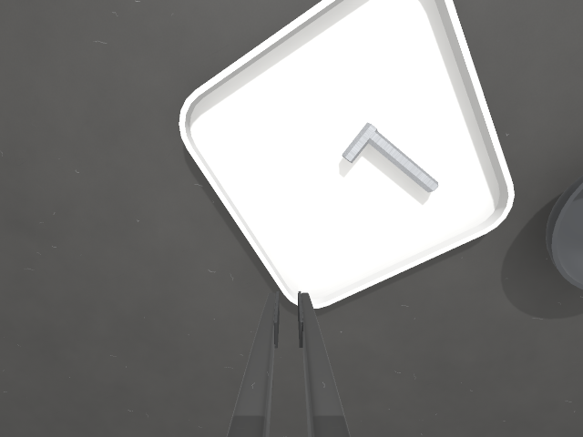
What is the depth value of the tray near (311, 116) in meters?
Approximately 0.16m
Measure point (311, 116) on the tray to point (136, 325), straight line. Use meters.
Approximately 0.232m
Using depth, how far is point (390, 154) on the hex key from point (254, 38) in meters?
Approximately 0.112m
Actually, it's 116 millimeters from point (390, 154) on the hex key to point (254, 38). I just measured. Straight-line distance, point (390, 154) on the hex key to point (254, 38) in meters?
0.116m
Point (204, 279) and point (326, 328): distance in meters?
Approximately 0.117m
